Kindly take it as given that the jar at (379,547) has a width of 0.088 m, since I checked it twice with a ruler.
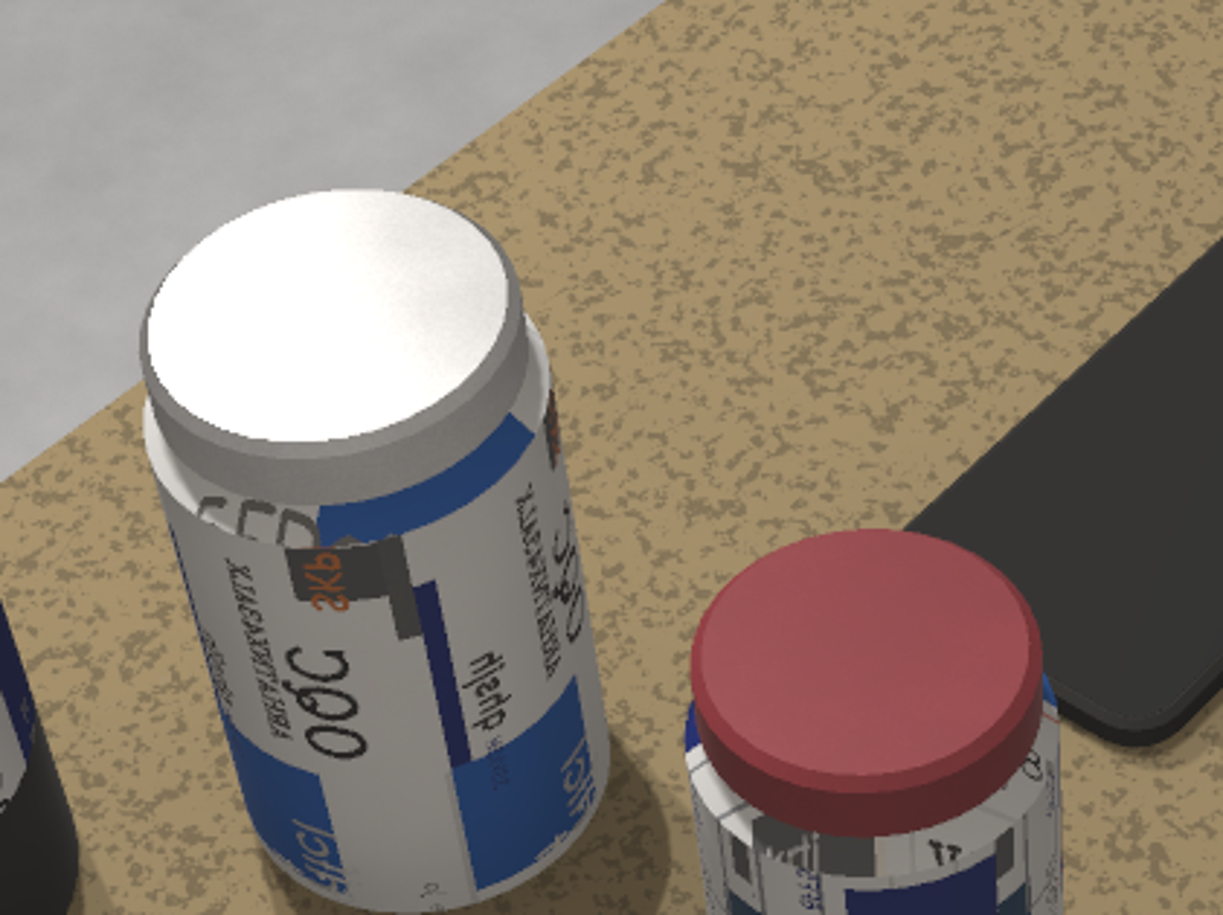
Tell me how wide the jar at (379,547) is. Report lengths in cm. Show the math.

Actual size = 8.8 cm (given)
So the width is 8.8 cm.
